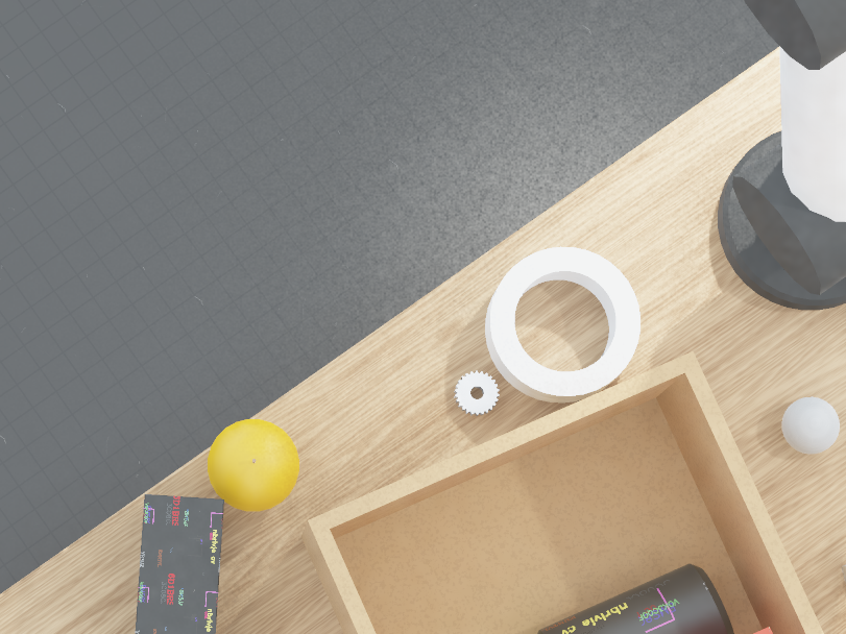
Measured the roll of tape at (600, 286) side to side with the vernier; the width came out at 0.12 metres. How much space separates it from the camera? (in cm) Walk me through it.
Real size = 12.0 cm (from the question)
Opposite edges: (506, 380), (617, 269)
Apparent size = √((617 − 506)² + (380 − 269)²) = 157 px
Focal length ≈ 3630 px
Distance from the camera = focal length × real size / apparent size = 3630 × 12.0 / 157 = 277.5 cm
